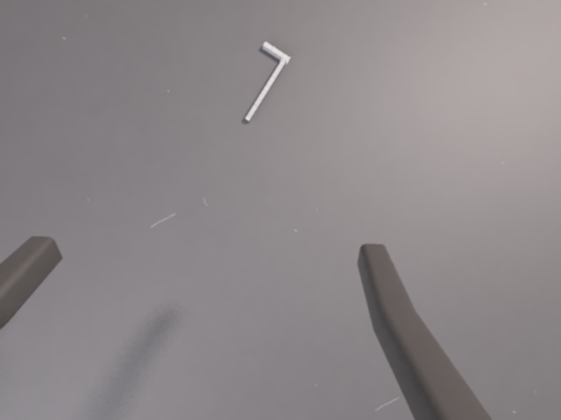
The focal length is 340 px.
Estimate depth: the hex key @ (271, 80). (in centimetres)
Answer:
21.9 centimetres
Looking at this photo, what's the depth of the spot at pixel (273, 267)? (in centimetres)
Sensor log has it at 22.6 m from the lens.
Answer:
Roughly 22.6 centimetres. The 22.6 m figure must have the wrong number or unit.
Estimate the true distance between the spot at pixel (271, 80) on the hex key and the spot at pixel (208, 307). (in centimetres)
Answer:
15.5 centimetres
